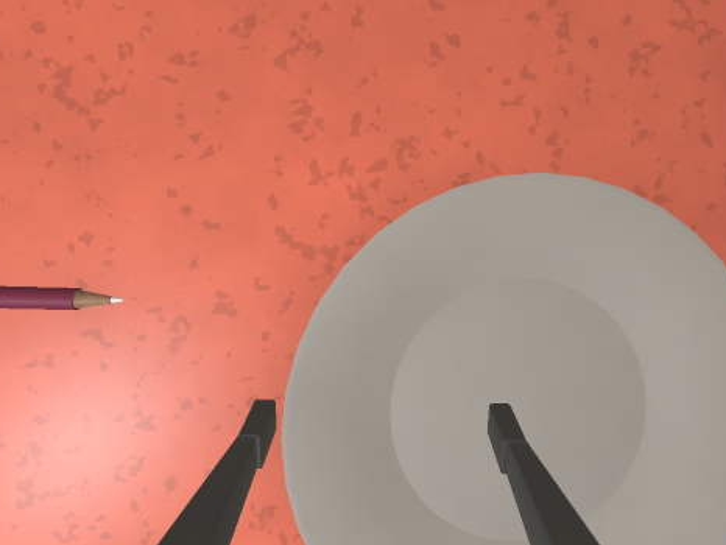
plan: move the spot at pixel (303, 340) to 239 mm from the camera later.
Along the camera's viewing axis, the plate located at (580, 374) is 206 mm out.
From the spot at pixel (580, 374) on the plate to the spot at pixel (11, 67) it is 277 mm.
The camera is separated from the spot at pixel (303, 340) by 177 mm.
